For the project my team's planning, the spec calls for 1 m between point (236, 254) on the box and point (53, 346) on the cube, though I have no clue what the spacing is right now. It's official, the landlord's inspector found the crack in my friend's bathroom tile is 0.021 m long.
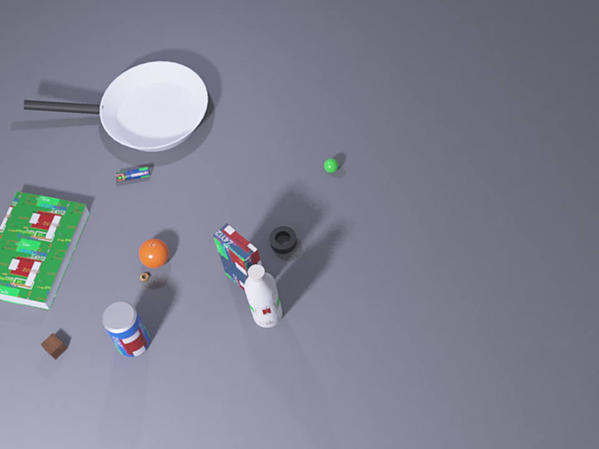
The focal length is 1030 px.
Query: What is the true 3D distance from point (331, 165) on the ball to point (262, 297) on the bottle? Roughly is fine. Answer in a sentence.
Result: As the crow flies, point (331, 165) on the ball to point (262, 297) on the bottle is 0.4 m.
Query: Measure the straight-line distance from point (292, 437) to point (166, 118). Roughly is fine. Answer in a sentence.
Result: In the real scene, point (292, 437) and point (166, 118) are separated by 0.8 m, point to point.
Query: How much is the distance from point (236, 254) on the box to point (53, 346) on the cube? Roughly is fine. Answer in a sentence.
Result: The 3D distance between point (236, 254) on the box and point (53, 346) on the cube comes to 0.4 m.
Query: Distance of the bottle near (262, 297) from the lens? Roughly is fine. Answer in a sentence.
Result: Along the camera's viewing axis, the bottle near (262, 297) is 1.9 m out.
